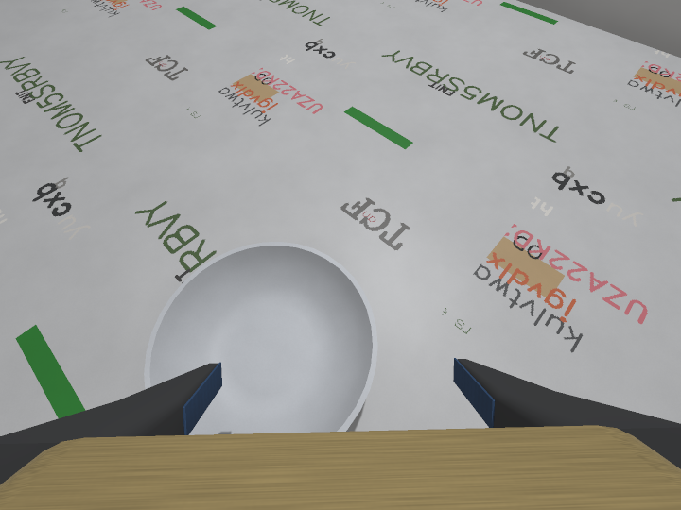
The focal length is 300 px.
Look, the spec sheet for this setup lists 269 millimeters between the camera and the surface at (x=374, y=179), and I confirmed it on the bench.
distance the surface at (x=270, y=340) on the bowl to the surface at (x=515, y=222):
212 millimeters.
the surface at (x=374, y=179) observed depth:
269 millimeters.
